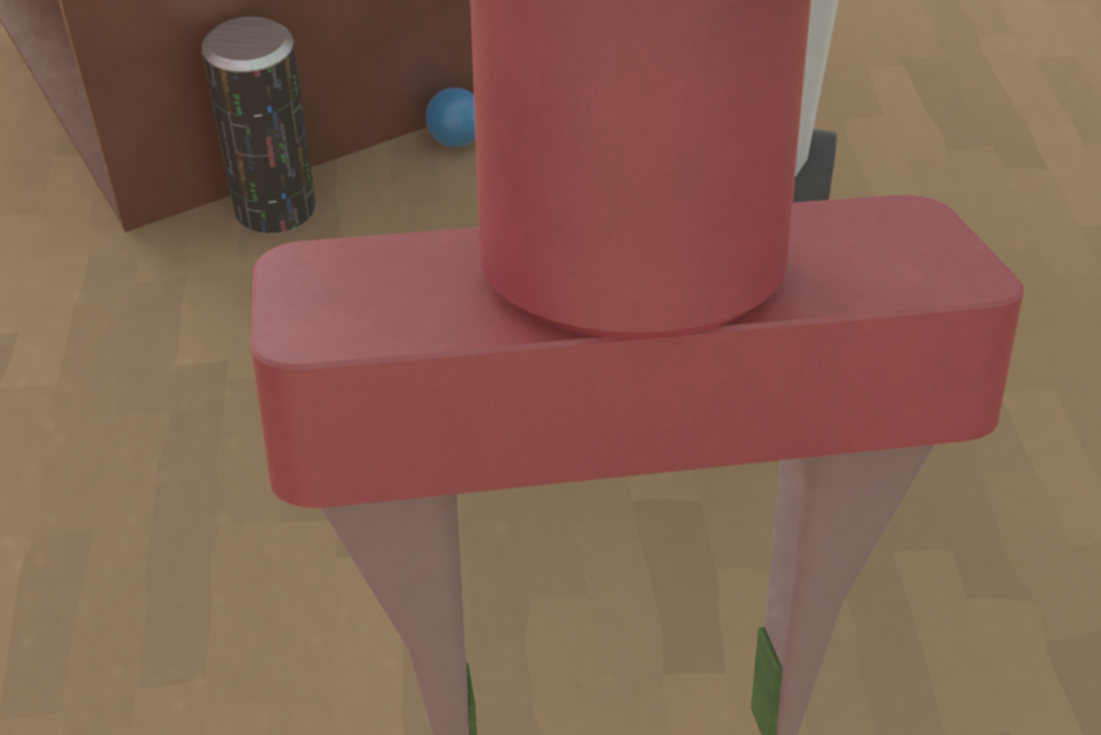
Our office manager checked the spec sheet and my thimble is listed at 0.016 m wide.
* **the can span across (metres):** 0.052
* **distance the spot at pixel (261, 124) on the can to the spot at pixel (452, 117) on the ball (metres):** 0.151
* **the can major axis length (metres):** 0.138
